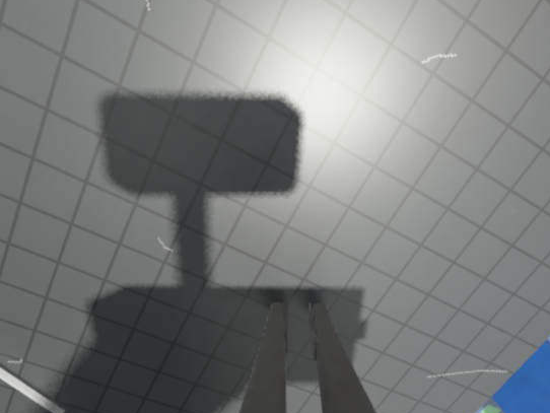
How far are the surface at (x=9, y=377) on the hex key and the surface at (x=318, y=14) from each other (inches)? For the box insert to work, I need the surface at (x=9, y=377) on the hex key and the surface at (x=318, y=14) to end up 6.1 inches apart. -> 8.5
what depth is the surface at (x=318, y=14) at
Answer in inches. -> 3.8
